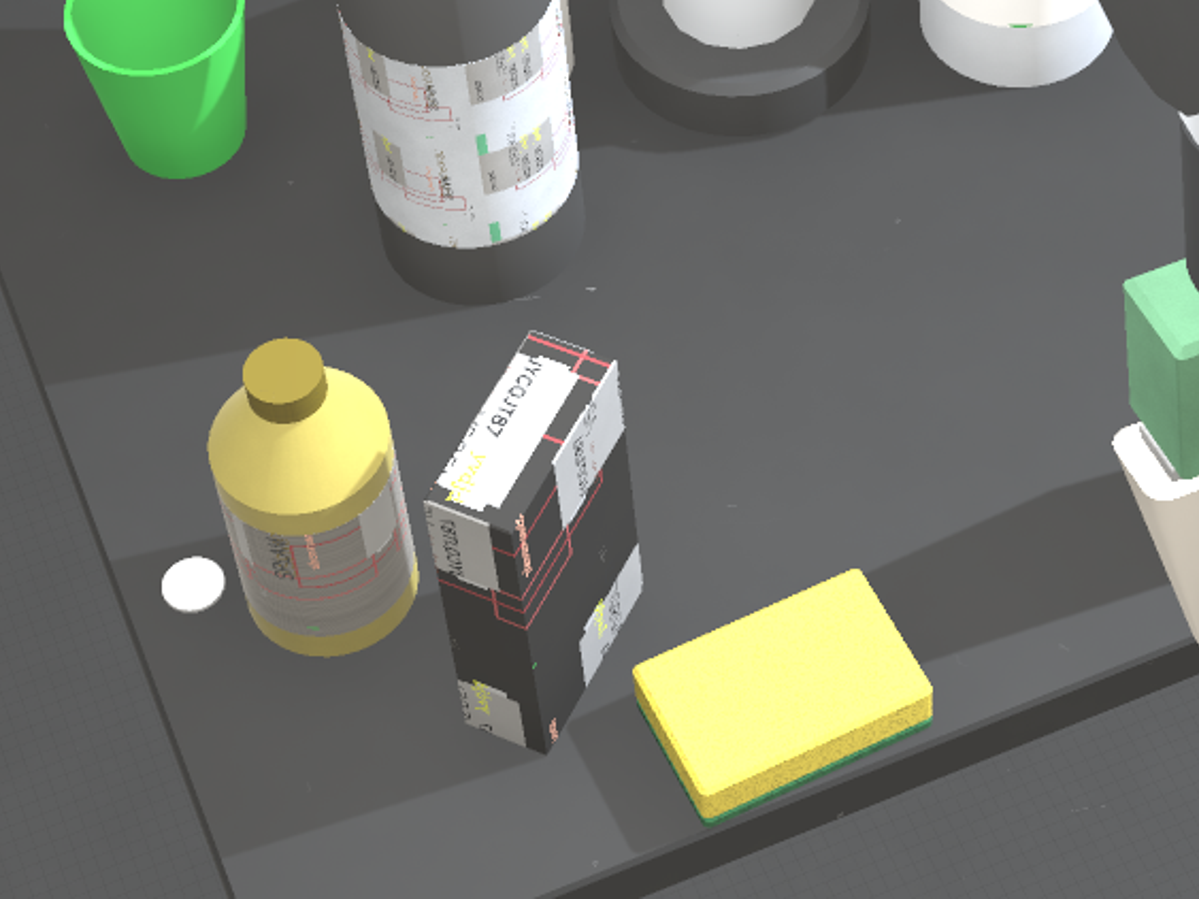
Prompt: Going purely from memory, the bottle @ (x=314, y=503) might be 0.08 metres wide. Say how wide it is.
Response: 0.07 metres

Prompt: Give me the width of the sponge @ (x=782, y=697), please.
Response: 0.07 metres

